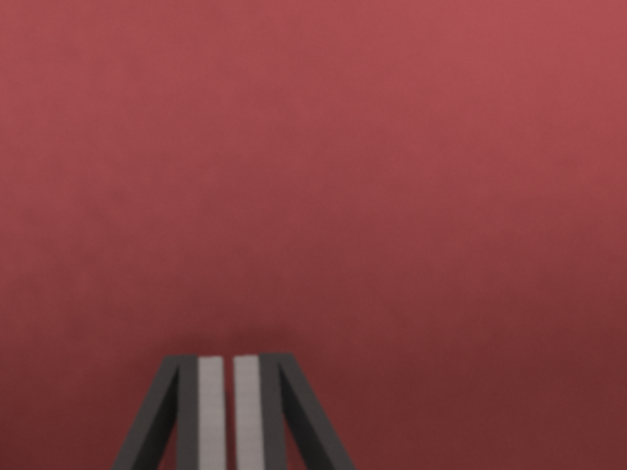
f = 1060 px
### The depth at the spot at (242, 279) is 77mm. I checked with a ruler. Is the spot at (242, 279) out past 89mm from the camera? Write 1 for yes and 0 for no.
0

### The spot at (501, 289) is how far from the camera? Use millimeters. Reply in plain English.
That's 82mm.

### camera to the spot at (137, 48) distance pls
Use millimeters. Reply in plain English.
The depth is 72mm.

